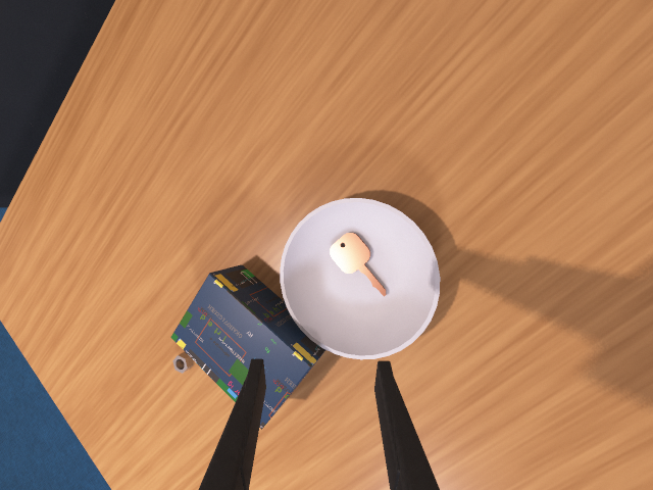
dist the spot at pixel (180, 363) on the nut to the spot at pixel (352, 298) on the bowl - 0.196 m
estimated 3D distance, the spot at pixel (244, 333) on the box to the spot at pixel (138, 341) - 0.176 m
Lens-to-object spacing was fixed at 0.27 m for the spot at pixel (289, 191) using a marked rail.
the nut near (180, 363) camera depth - 0.316 m
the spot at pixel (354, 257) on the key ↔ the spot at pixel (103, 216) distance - 0.264 m
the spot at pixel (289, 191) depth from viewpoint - 0.27 m
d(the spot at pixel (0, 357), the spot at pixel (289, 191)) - 1.825 m
